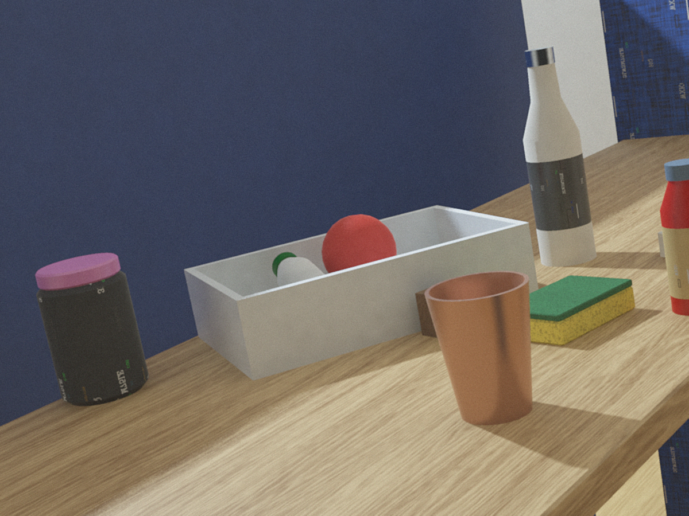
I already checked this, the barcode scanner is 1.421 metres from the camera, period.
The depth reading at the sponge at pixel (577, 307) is 0.927 metres.
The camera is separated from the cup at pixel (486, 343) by 0.757 metres.
